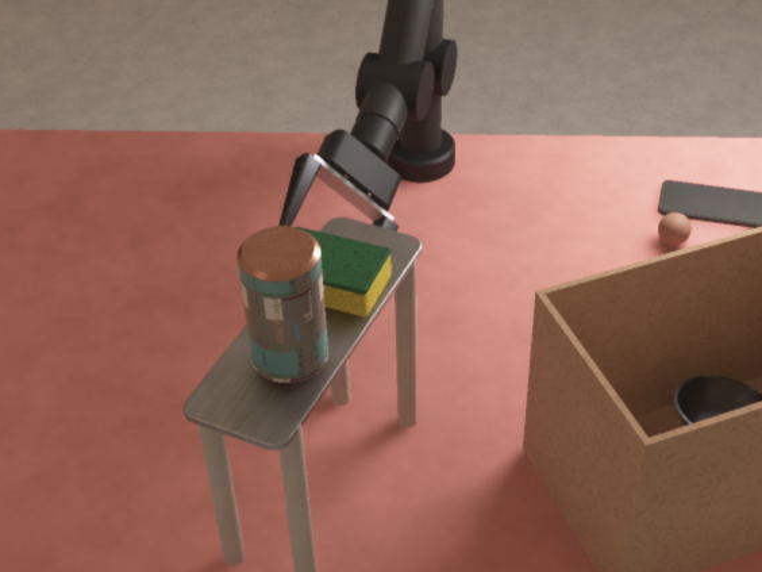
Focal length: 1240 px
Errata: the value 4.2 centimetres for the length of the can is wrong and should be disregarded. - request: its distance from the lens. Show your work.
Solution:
Physical size ≈ 13.2 cm
Opposite edges: (274, 226), (296, 381)
Size in the image = √((296 - 274)² + (381 - 226)²) = 157 px
Depth = focal length × physical size / size in the image = 1240 × 13.2 / 157 = 104.3 cm
